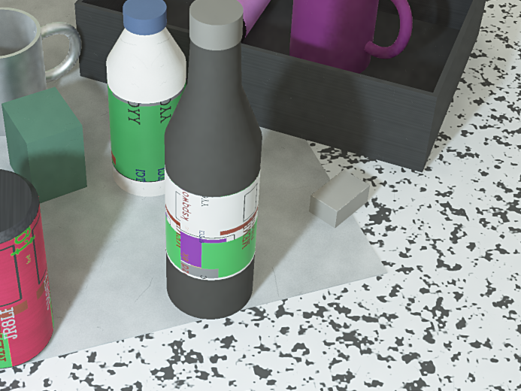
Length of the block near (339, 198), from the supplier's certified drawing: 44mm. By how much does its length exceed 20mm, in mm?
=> 24mm
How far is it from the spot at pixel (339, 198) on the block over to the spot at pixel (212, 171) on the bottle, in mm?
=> around 183mm
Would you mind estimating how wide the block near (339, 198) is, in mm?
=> around 29mm
